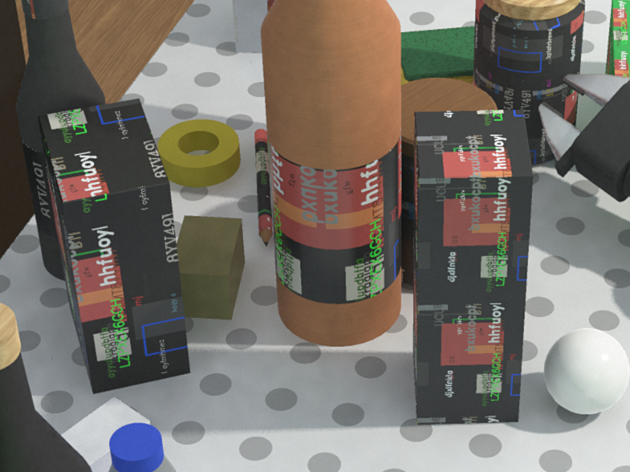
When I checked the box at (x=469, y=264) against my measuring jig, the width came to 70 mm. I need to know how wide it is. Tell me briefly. 70 mm wide.
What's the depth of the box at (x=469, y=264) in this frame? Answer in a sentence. The camera is 1094 mm from the box at (x=469, y=264).
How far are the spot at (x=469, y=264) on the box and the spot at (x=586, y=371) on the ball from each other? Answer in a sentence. I get 120 mm.
